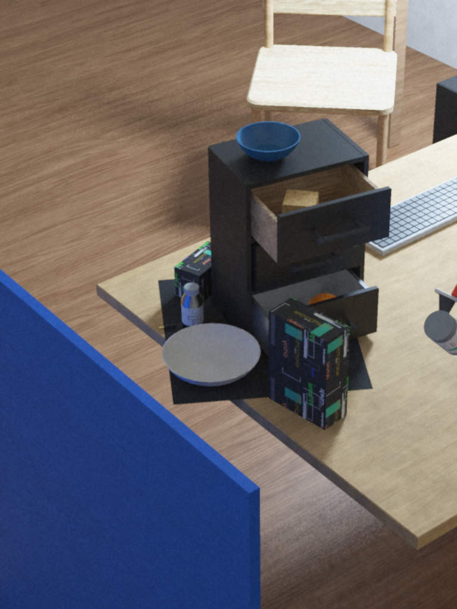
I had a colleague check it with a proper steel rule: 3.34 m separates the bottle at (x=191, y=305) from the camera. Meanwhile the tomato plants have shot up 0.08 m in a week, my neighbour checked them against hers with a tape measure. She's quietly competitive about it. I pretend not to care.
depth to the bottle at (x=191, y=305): 3.34 m
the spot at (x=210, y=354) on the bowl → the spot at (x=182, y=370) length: 0.09 m
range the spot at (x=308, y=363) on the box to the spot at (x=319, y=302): 0.25 m
